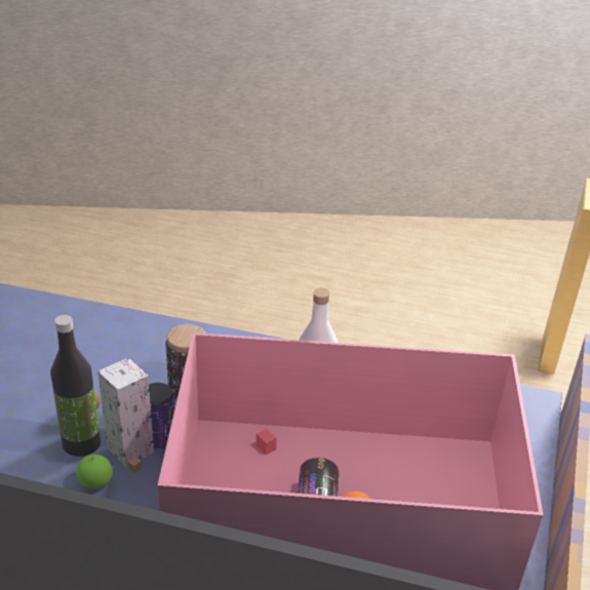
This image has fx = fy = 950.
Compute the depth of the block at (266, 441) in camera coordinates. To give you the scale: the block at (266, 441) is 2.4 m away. 2.4 m, going by the figure you gave.
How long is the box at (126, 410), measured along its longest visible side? 0.25 m.
